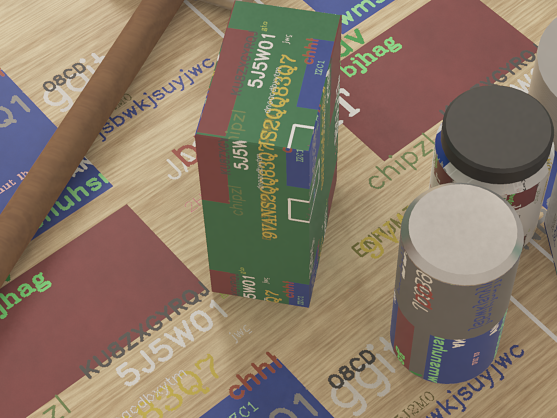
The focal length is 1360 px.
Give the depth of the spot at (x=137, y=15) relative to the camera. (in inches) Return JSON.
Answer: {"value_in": 37.4}
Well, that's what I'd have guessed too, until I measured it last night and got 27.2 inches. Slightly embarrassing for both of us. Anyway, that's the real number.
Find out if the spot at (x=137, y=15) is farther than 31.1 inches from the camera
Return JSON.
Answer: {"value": false}
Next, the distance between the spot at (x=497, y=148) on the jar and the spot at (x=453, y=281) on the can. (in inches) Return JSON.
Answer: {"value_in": 3.2}
